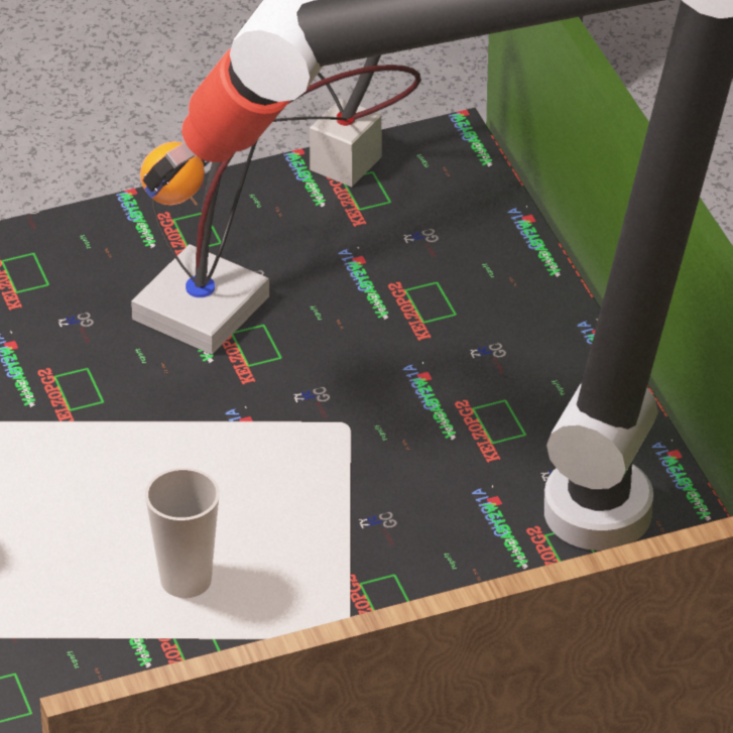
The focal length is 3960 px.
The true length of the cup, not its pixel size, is 0.12 m.
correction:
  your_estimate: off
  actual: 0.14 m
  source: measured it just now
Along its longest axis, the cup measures 0.14 m.
